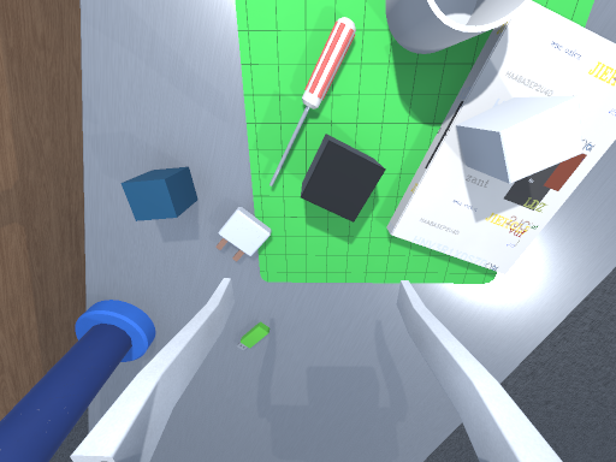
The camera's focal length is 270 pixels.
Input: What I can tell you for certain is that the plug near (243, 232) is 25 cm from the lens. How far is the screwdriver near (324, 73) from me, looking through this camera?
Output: 19.3 cm
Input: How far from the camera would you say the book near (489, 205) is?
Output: 23.2 cm
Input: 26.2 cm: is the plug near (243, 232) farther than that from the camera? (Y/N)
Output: N
